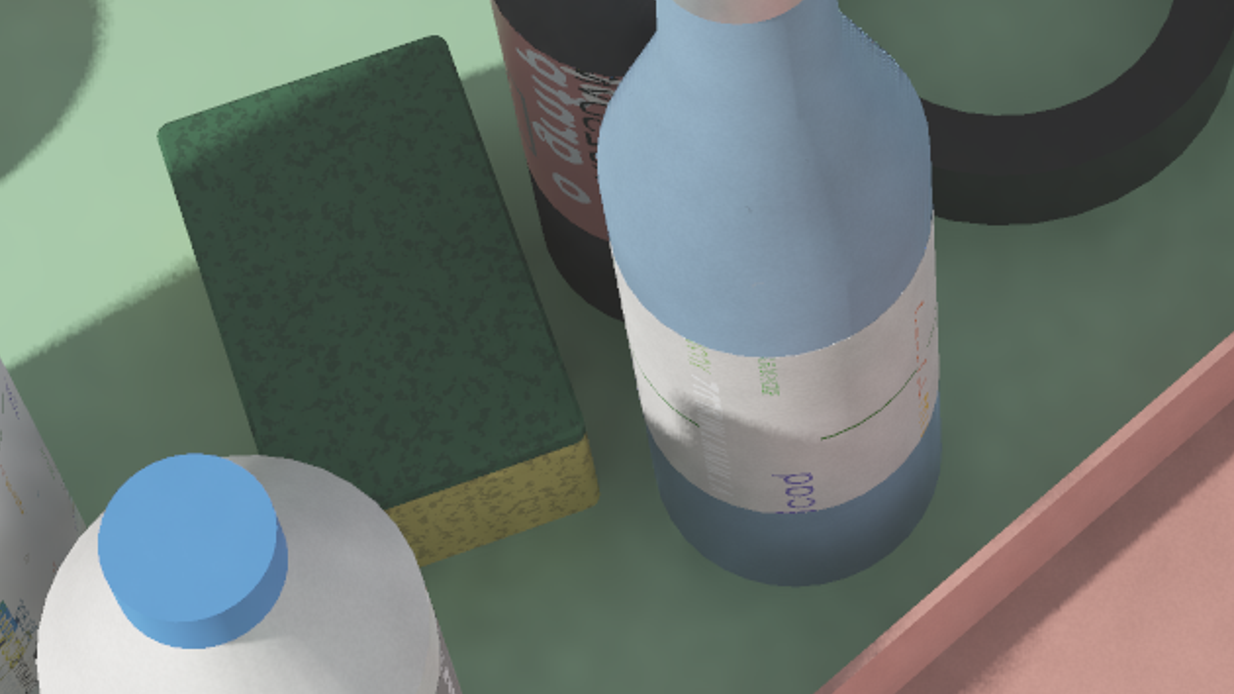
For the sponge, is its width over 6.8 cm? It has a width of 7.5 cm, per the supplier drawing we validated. Yes.
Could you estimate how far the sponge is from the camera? The depth is 103.5 cm.
